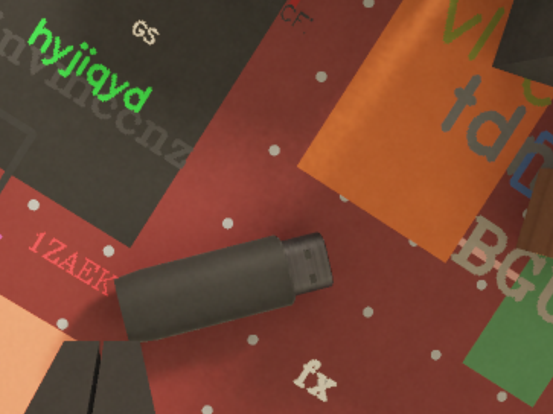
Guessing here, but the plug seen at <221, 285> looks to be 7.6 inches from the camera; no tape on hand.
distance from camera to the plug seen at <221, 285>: 6.8 inches.
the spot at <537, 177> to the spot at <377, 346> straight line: 2.1 inches.
